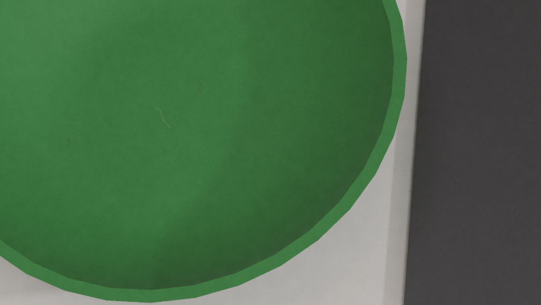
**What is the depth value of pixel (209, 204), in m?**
Around 0.387 meters.

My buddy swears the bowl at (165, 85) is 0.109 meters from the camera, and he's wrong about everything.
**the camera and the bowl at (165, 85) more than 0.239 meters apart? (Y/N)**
Y

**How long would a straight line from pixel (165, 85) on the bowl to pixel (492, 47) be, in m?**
My estimate is 0.081 meters.

